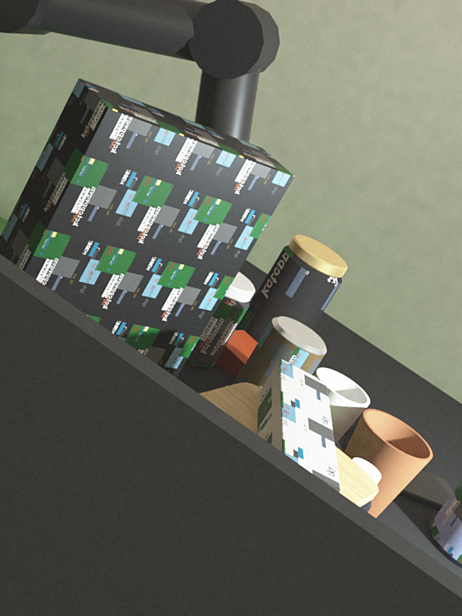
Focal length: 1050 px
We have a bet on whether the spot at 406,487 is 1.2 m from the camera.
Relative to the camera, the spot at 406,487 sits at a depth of 1.192 m.
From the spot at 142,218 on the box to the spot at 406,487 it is 0.507 m.
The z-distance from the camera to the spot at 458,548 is 1.098 m.
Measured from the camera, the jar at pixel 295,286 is 1.284 m away.
